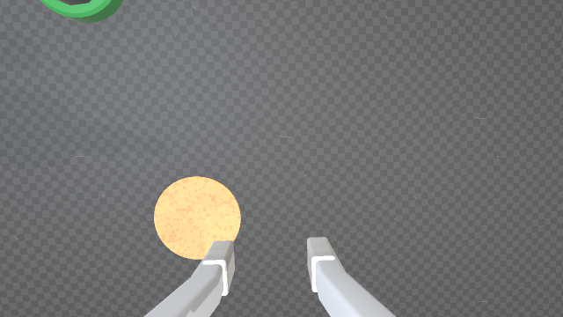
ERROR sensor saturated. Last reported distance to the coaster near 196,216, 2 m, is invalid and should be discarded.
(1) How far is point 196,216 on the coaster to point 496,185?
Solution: Point 196,216 on the coaster and point 496,185 are 0.361 m apart.
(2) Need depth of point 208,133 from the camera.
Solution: The depth of point 208,133 is 0.337 m.
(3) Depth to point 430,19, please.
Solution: Point 430,19 is at a depth of 0.334 m.
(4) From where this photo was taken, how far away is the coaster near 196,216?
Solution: The range from the camera to the coaster near 196,216 is 0.344 m.
